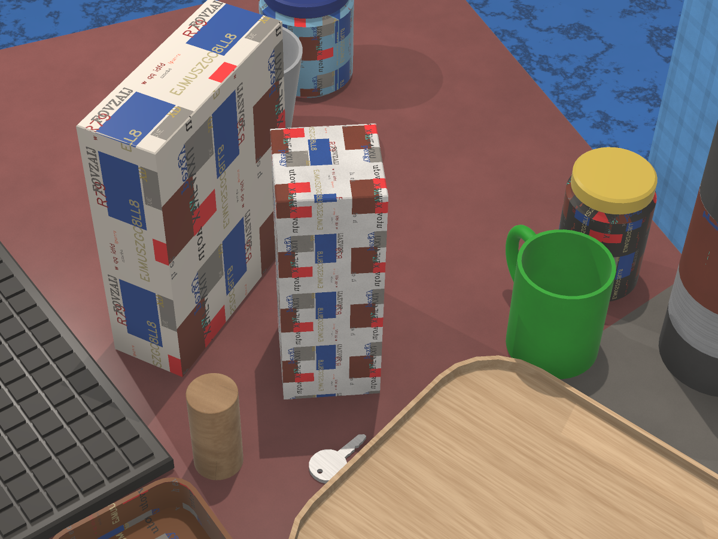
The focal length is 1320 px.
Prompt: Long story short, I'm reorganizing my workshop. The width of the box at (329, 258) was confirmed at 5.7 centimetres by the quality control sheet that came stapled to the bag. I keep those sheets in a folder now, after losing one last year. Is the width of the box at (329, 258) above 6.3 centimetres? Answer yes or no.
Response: No

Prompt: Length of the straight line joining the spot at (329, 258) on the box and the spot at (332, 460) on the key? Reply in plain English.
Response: As the crow flies, the spot at (329, 258) on the box to the spot at (332, 460) on the key is 12 centimetres.

